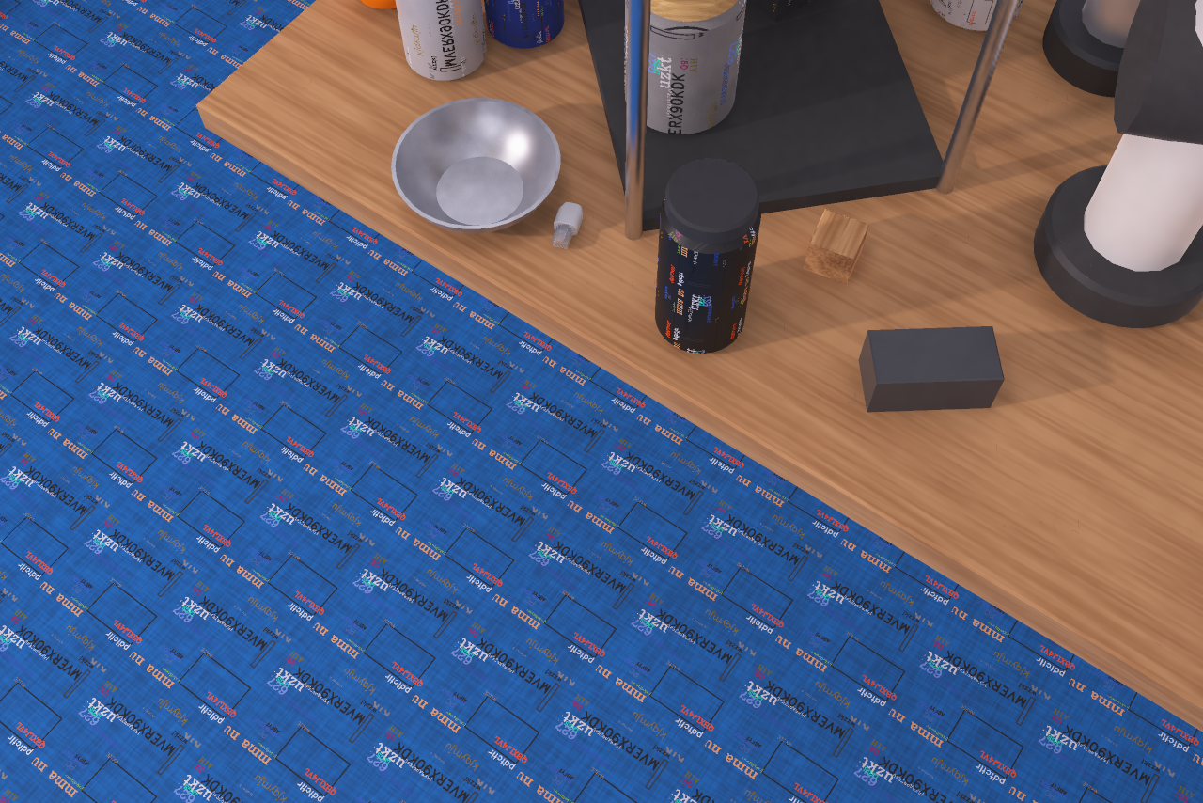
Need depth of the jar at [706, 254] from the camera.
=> ~80.1 centimetres
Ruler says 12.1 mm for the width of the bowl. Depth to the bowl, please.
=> ~98.6 centimetres
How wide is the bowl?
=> It looks closer to 12.1 centimetres, so I'd double-check that 12.1 mm.
